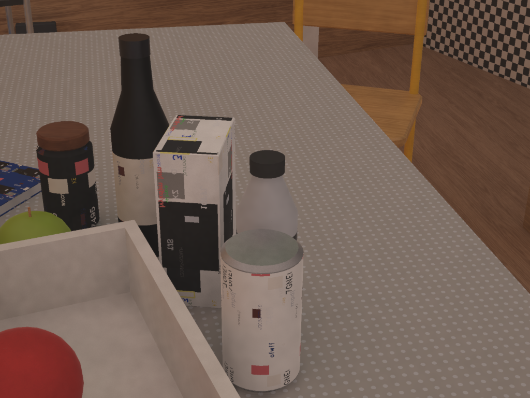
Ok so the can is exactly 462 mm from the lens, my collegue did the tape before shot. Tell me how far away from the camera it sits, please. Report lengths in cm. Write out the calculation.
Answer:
Distance from the camera = 46.2 cm, as given
No estimate is needed, so the answer is 46.2 cm.
